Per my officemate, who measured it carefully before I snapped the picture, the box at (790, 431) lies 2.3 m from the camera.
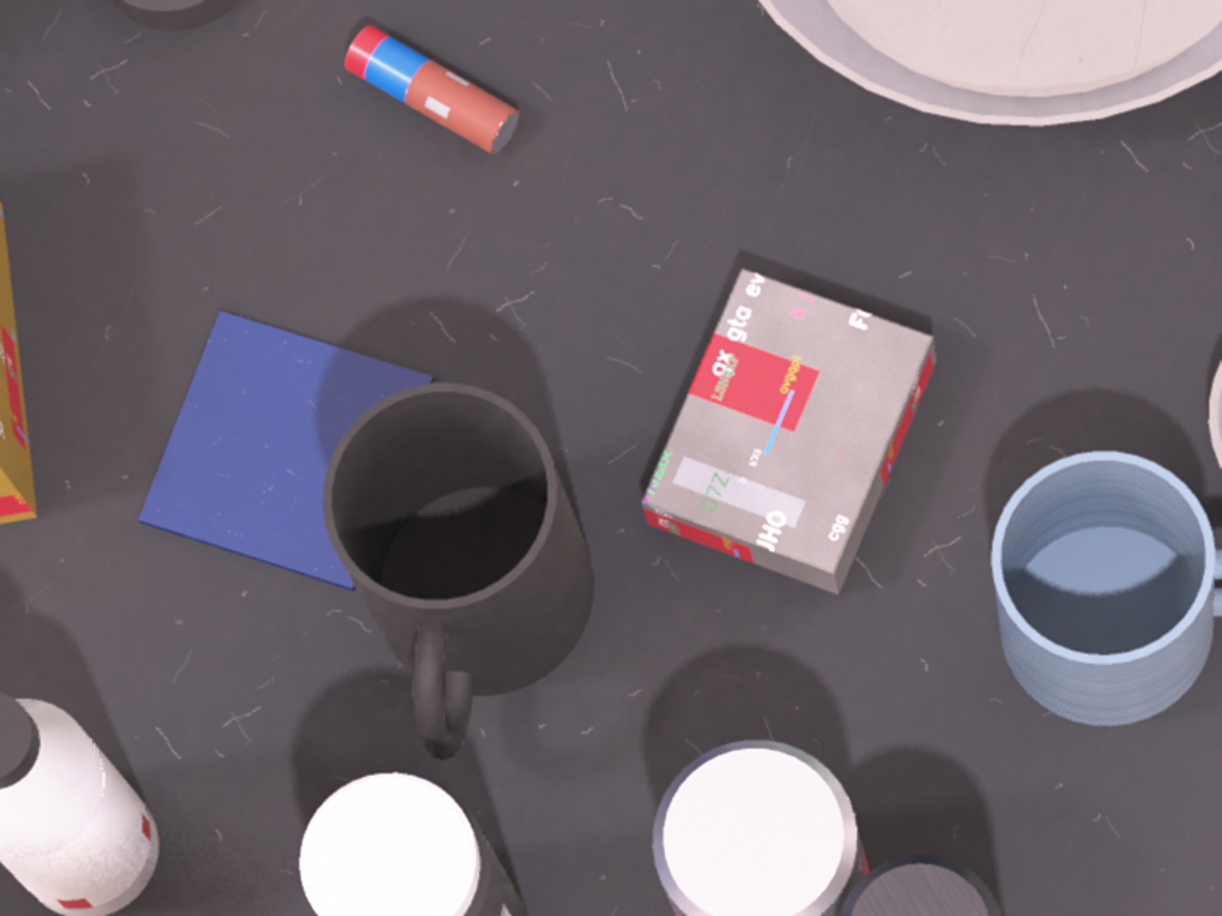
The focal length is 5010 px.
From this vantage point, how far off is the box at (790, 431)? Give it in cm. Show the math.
Depth ≈ 230.0 cm (your figure)
There's nothing to calculate: the depth is 230.0 cm.
